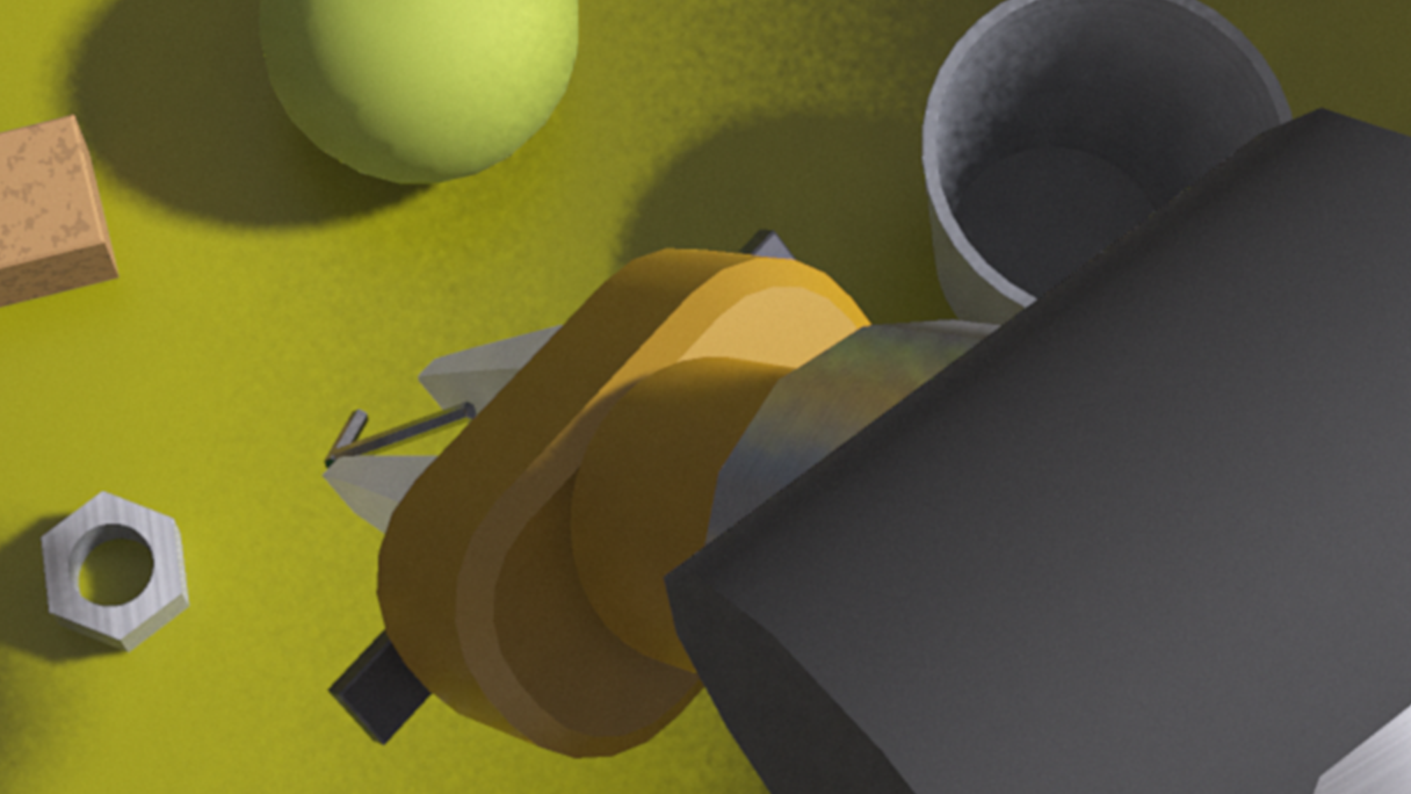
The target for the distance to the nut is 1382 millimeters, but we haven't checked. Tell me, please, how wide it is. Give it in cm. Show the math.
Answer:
Distance ≈ 74.7 cm
Opposite edges: (55, 616), (175, 527)
Apparent size = √((175 − 55)² + (616 − 527)²) = 149 px
Focal length ≈ 3090 px
Physical size = distance × apparent size / focal length = 74.7 × 149 / 3090 = 3.6 cm
